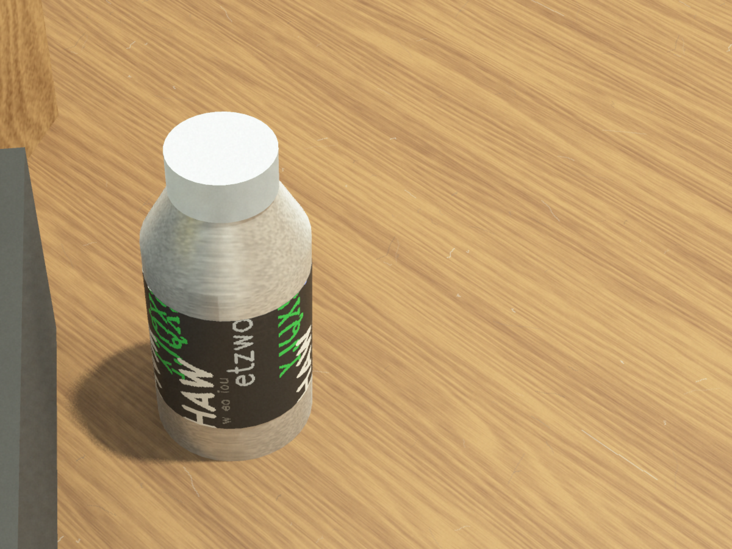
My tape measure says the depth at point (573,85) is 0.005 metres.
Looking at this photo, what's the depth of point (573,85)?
Roughly 0.584 metres. The 0.005 metres figure must have the wrong number or unit.
